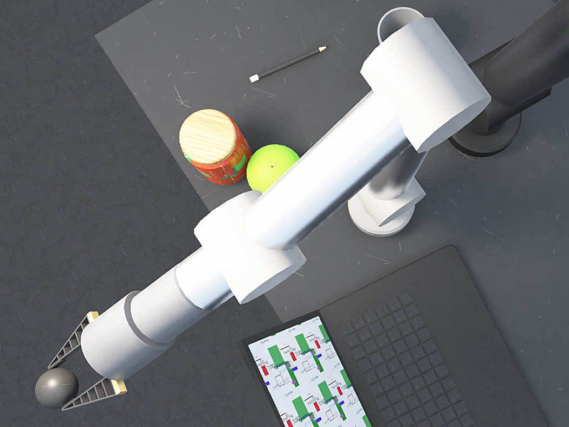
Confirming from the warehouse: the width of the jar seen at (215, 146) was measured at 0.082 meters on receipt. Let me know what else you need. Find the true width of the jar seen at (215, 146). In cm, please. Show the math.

True size = 8.2 cm, as given
Answer: 8.2 cm
